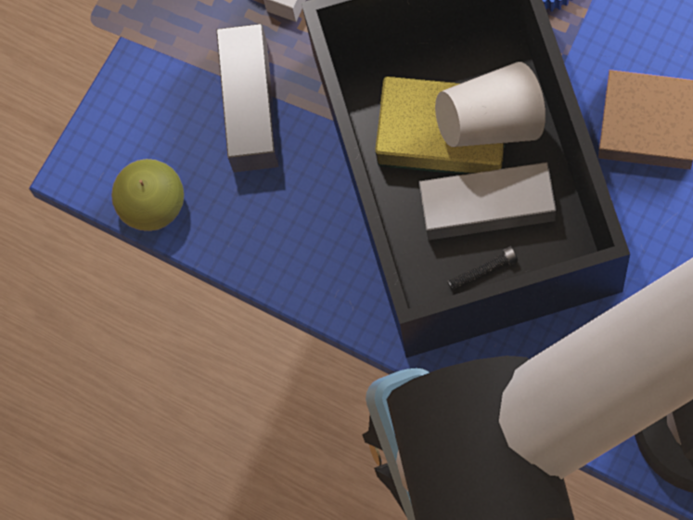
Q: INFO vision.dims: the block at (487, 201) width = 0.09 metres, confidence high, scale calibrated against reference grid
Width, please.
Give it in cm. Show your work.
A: Real span = 9.0 cm (as stated)
So the width is 9.0 cm.
